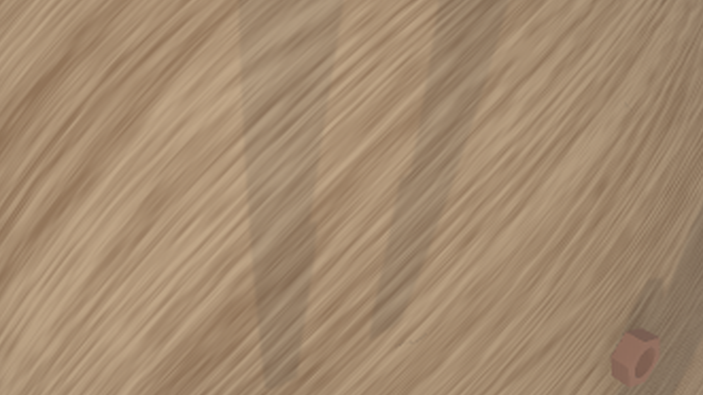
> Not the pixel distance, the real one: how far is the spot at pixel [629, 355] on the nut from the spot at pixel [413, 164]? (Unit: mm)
Roughly 113 mm.
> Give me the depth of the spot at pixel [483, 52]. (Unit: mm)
The camera is 104 mm from the spot at pixel [483, 52].
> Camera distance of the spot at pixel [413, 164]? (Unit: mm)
Around 103 mm.
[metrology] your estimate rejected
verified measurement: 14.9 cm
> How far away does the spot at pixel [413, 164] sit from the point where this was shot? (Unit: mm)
Based on your figure, 149 mm.
